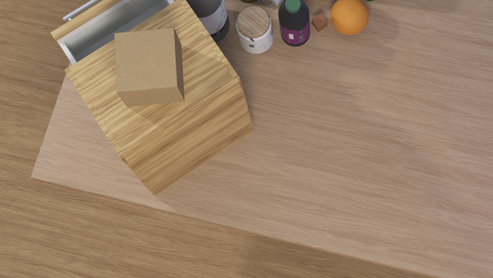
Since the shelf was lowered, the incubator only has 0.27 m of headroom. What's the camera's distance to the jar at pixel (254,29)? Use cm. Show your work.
Real span ≈ 7.0 cm
Opposite edges: (238, 34), (271, 25)
Apparent span = √((271 - 238)² + (34 - 25)²) = 34 px
Focal length ≈ 980 px
Depth = focal length · real span / apparent span = 980 · 7.0 / 34 = 201.8 cm
